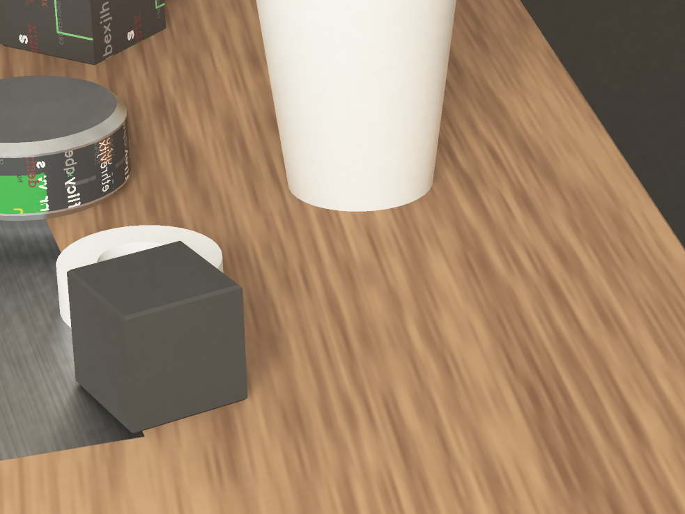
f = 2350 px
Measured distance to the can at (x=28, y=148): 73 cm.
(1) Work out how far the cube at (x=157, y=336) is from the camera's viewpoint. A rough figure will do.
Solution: 61 cm
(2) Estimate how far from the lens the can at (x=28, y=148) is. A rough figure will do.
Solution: 73 cm
